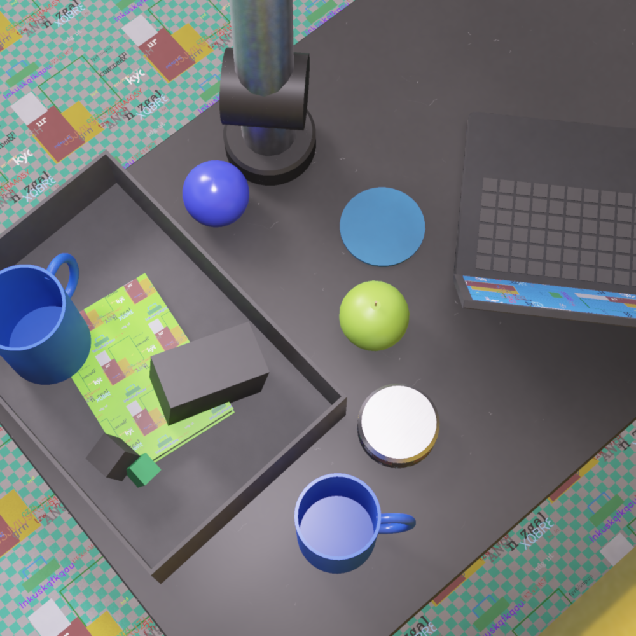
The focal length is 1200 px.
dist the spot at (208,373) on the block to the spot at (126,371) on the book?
Around 125mm, point to point.

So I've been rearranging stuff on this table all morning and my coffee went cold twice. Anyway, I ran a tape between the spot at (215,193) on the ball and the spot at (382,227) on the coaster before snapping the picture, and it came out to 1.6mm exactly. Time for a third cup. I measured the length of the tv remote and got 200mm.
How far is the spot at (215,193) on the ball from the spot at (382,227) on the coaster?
It looks closer to 194mm, so I'd double-check that 1.6mm.

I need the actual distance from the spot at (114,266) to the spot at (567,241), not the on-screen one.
Looks like 504mm.

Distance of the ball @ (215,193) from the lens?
That's 1288mm.

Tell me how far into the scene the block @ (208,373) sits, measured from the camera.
Maybe 1196mm.

